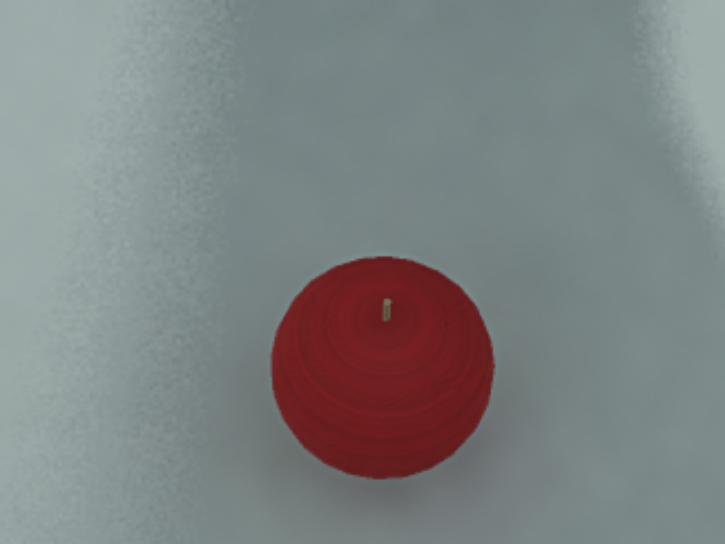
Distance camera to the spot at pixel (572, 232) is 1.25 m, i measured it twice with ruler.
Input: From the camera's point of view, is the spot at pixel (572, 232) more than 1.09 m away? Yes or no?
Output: Yes.
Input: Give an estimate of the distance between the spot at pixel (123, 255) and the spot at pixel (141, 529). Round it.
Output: 0.14 m.
